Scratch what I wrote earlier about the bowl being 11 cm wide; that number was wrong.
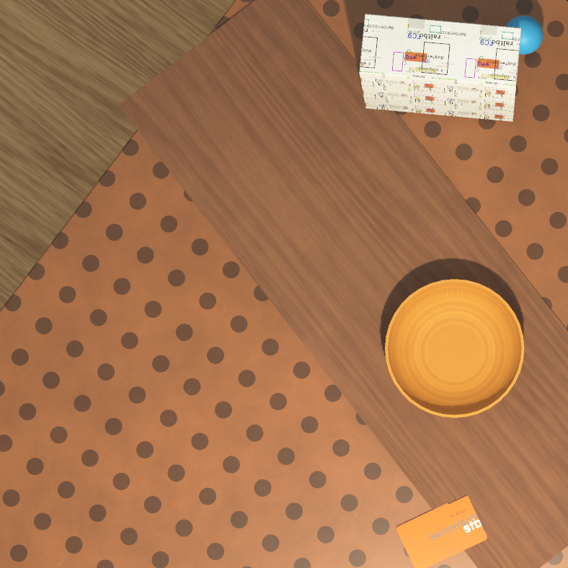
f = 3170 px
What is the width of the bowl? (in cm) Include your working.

Distance ≈ 344.2 cm
Edges: (405, 299), (503, 397)
Size in the image = √((503 - 405)² + (397 - 299)²) = 139 px
True size = distance · size in the image / focal length = 344.2 · 139 / 3170 = 15.1 cm
